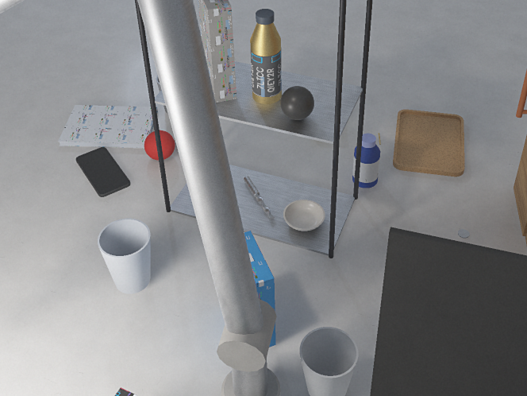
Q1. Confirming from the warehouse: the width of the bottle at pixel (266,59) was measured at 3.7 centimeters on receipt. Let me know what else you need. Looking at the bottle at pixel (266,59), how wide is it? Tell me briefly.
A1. Width-wise, the bottle at pixel (266,59) comes in at 3.7 centimeters.

